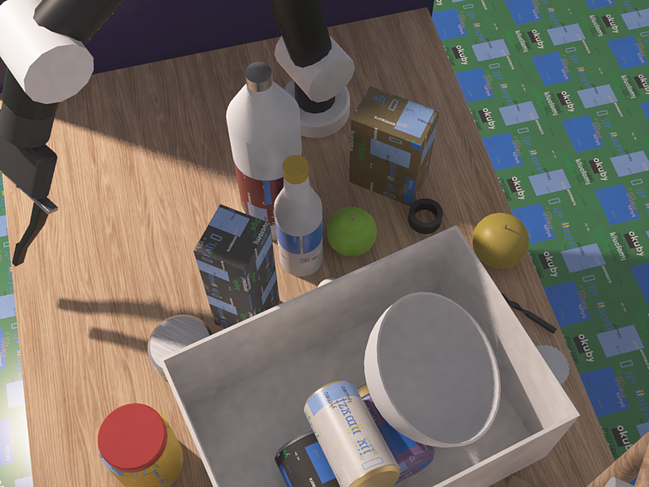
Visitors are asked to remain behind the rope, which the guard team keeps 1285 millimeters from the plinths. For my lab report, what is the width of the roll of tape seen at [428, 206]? 47 millimeters
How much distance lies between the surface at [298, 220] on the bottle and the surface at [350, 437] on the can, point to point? 276 millimeters
